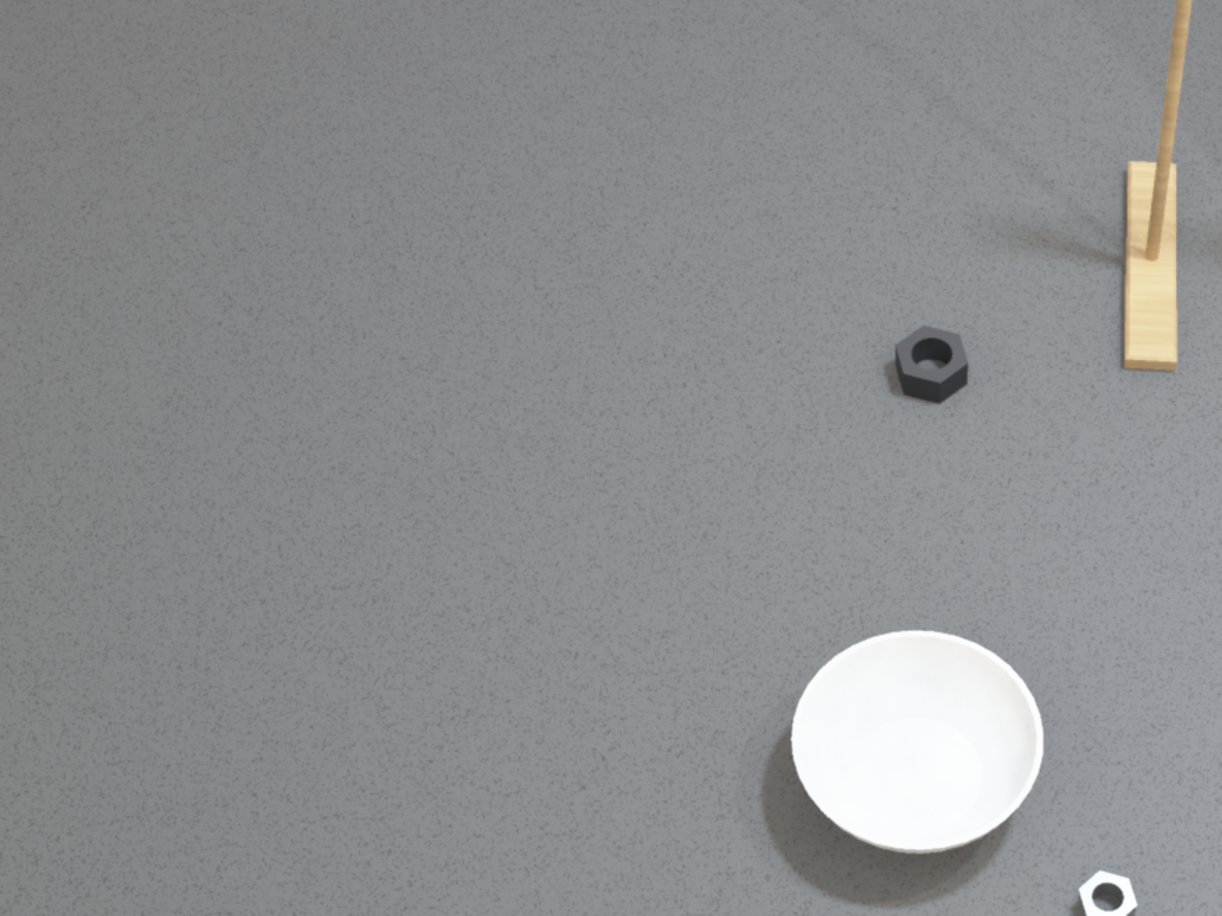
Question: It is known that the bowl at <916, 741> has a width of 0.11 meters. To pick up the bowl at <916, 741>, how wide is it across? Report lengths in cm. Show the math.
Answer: Actual span = 11.0 cm, as given
No estimate is needed, so the answer is 11.0 cm.
